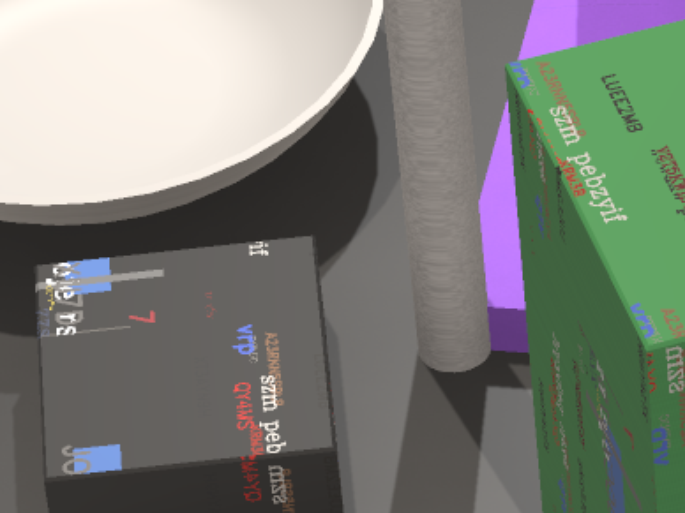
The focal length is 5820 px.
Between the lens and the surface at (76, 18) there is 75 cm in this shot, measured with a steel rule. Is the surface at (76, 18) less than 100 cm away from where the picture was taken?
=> yep
